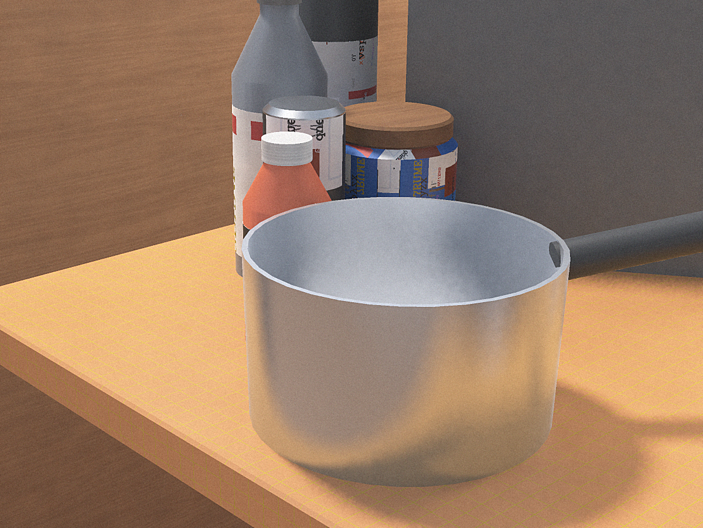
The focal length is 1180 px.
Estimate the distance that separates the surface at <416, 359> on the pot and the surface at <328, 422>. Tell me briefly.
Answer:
About 2.2 inches apart.
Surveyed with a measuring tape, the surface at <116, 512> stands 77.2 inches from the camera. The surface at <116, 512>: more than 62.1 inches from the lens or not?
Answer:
yes
